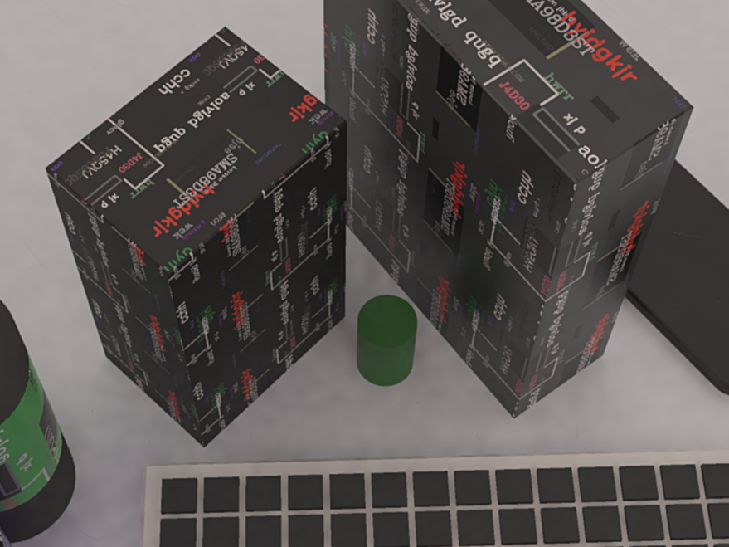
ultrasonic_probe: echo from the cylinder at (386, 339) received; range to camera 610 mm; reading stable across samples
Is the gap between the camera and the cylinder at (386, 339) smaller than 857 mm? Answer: yes
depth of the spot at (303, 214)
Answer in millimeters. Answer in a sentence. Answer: The depth is 547 mm.
